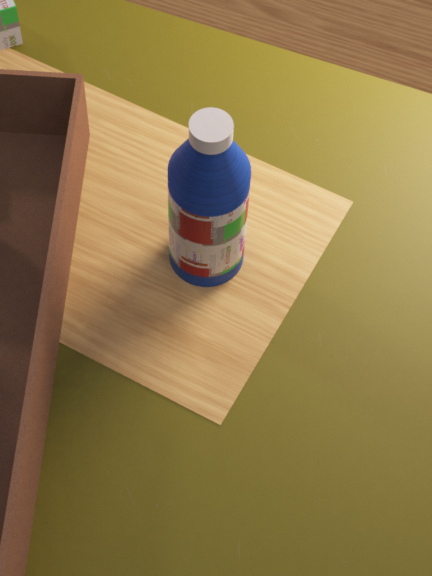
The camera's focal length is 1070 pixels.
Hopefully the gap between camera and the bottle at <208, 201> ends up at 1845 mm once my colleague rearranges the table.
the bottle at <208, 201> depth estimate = 738 mm
